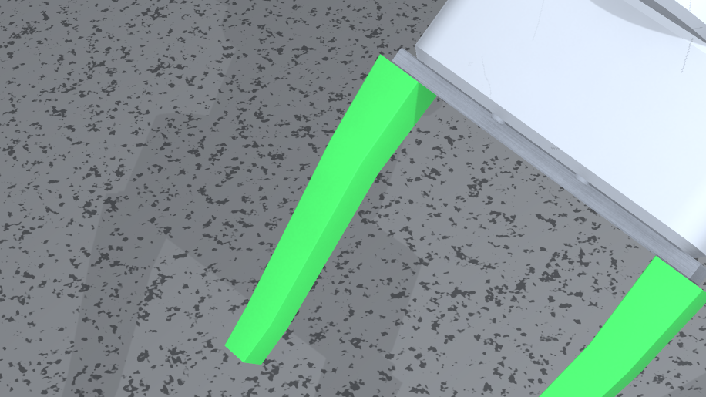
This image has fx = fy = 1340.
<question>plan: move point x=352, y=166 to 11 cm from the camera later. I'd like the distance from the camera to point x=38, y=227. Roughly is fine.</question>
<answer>About 69 cm.</answer>
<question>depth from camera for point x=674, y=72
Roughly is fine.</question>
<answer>About 40 cm.</answer>
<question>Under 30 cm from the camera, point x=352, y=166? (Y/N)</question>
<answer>N.</answer>
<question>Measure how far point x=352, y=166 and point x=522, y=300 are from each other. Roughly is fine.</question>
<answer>About 23 cm.</answer>
